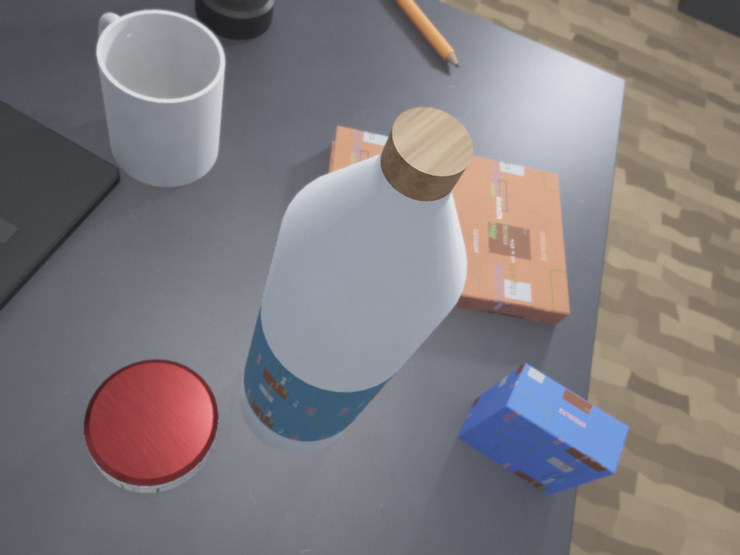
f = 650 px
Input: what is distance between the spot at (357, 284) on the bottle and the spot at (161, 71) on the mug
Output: Measured point to point, the spot at (357, 284) on the bottle and the spot at (161, 71) on the mug are 37.5cm apart.
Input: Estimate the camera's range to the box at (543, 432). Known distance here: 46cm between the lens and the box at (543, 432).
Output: Seen from the camera, the box at (543, 432) lies at a depth of 46cm.
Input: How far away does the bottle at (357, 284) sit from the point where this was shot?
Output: The camera depth at the bottle at (357, 284) is 27.6cm.
